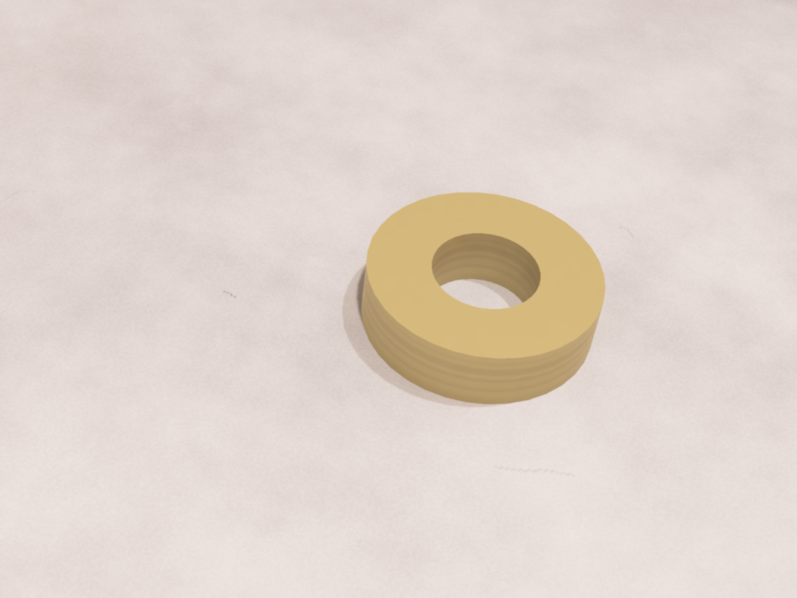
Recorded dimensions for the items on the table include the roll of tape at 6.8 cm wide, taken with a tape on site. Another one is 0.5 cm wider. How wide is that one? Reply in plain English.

Going by the figure you gave, it's 7.3 cm.

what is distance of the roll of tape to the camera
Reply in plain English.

36.9 cm from the camera.

